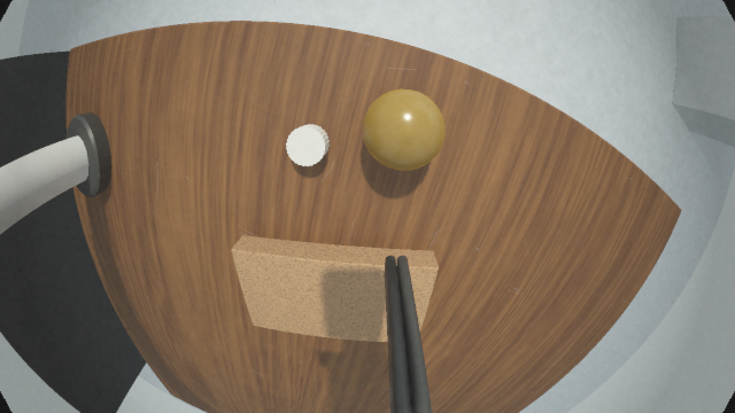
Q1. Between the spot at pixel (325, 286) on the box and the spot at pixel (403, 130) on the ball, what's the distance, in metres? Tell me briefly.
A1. Estimated: 0.118 meters.

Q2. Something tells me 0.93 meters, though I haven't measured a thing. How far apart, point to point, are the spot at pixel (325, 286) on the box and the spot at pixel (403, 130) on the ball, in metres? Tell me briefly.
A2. It's about 0.118 meters.

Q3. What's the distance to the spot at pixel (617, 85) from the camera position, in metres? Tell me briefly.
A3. I'd estimate 0.714 meters.

